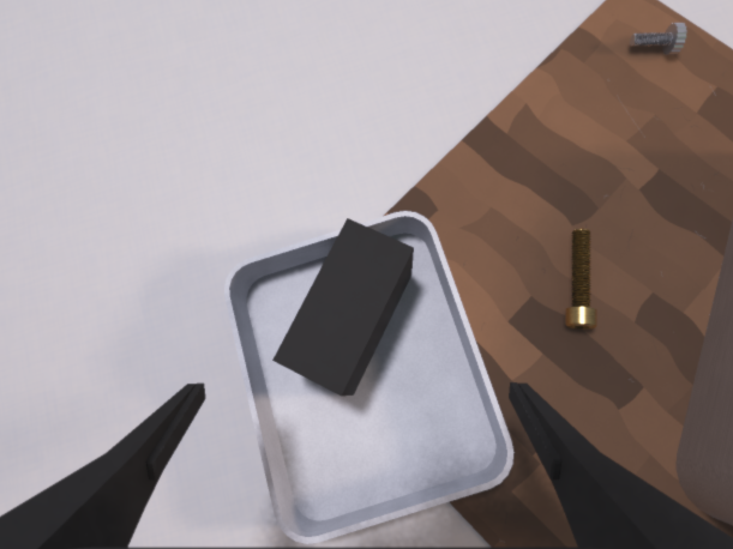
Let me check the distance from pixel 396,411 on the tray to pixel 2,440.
18.3 cm
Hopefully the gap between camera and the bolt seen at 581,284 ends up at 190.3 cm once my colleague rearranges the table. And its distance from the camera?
21 cm
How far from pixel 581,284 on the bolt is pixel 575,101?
9.8 cm
